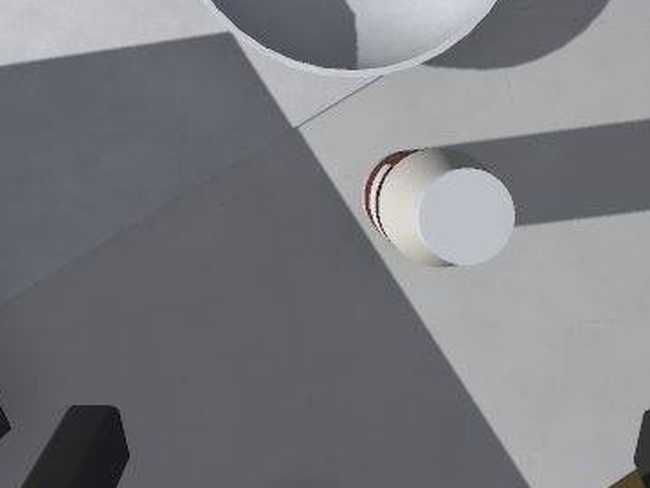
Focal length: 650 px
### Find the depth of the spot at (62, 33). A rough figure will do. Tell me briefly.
About 30 cm from the camera.

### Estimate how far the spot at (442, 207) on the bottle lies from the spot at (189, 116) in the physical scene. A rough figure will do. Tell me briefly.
Close to 16 cm.

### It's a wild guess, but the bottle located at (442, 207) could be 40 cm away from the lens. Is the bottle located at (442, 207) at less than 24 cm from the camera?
yep

